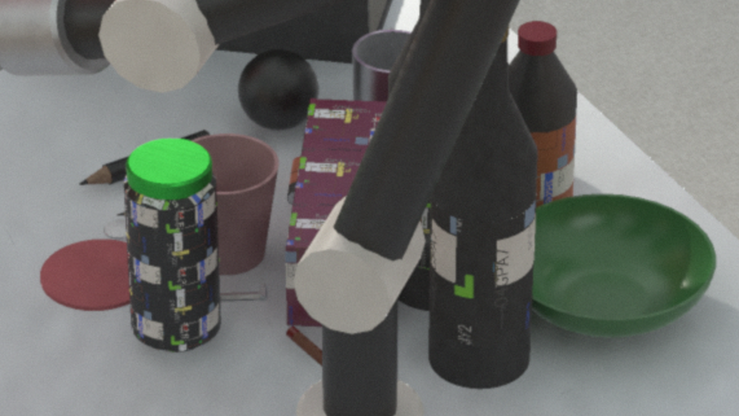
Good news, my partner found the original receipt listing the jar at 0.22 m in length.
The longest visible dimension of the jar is 0.22 m.
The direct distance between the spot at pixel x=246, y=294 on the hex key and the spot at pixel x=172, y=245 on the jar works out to 0.17 m.
